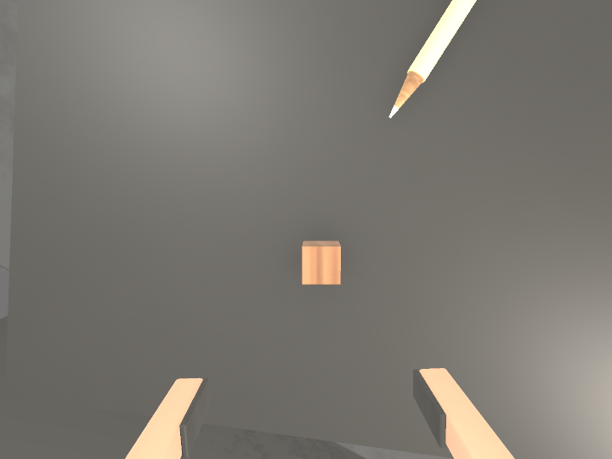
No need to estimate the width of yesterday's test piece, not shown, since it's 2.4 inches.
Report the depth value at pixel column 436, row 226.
About 6.6 inches
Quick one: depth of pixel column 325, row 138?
About 6.5 inches
